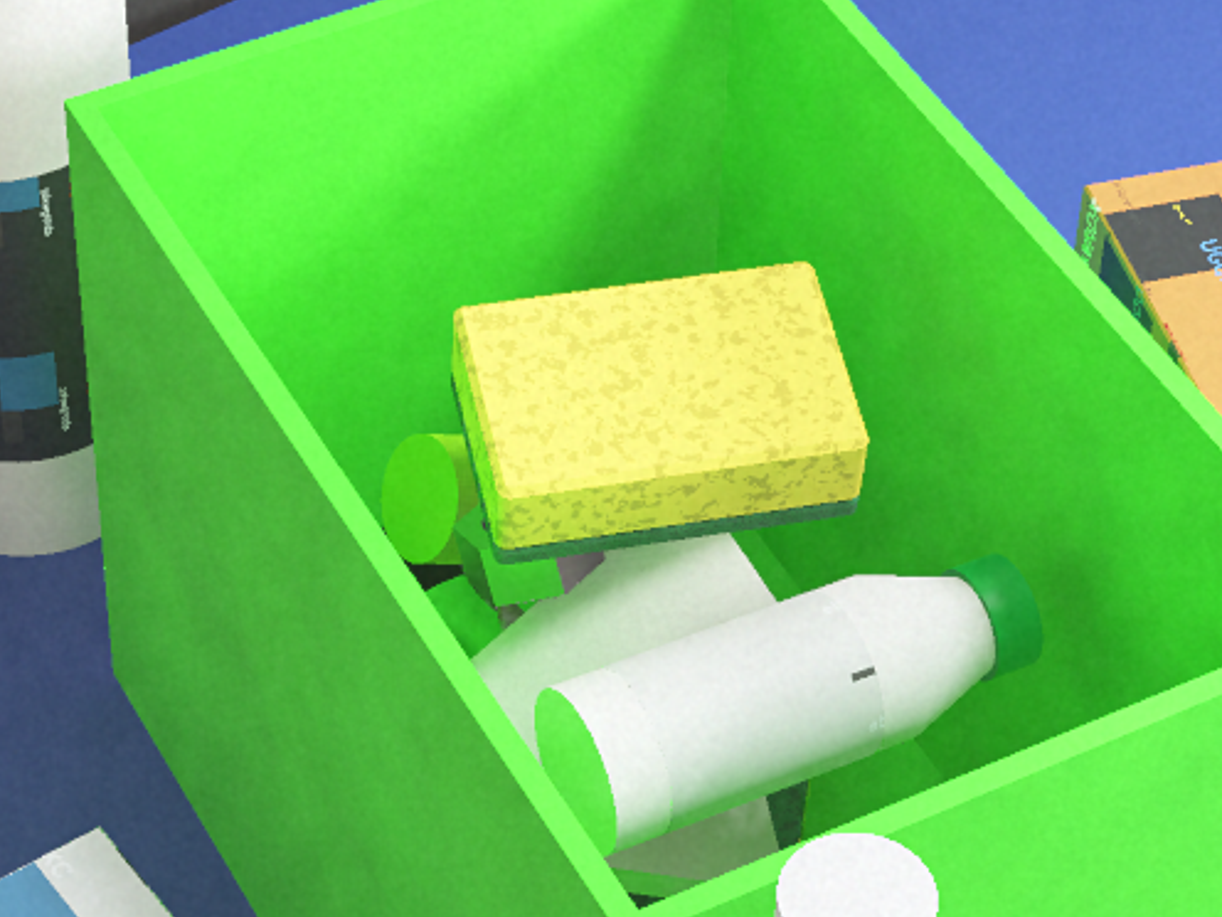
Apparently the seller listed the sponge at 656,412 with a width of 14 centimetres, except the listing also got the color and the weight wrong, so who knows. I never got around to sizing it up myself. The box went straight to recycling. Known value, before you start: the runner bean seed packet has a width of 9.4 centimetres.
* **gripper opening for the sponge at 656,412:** 7 centimetres
